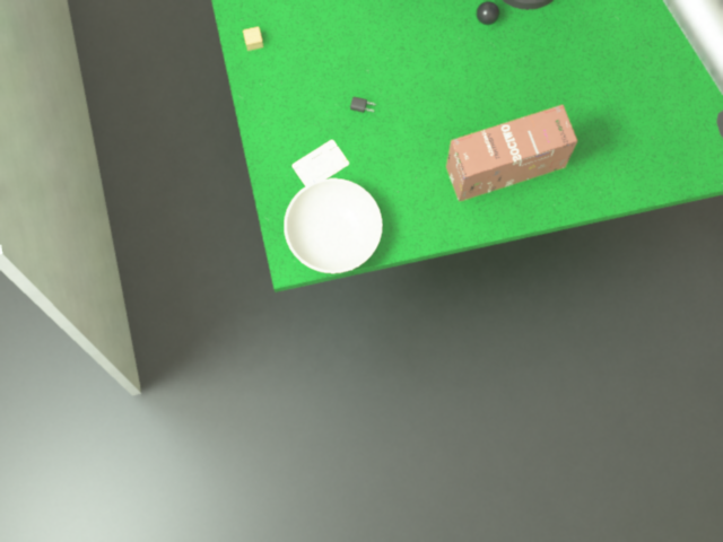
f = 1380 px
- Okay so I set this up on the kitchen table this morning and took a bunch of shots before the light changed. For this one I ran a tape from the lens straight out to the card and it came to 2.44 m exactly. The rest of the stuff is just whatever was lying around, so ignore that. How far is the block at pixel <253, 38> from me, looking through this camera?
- 2.47 m
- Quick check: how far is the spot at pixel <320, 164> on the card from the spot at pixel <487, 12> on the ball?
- 0.4 m
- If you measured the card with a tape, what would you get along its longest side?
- 0.08 m
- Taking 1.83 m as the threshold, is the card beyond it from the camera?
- Yep
